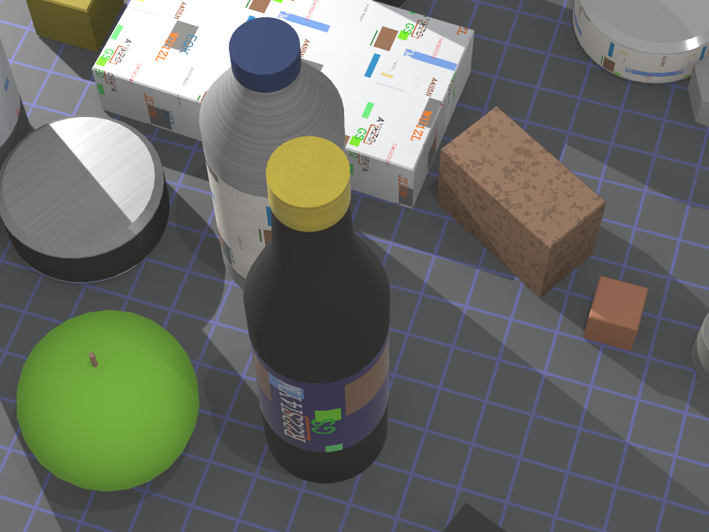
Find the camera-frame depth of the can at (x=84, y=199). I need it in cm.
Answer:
77.6 centimeters
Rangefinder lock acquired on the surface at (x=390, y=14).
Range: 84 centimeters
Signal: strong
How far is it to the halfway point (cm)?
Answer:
42 centimeters
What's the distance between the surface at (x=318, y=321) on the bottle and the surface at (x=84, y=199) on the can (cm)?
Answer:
22.2 centimeters
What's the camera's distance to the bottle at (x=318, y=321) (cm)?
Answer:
61.5 centimeters
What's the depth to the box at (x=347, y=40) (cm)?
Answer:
83.2 centimeters
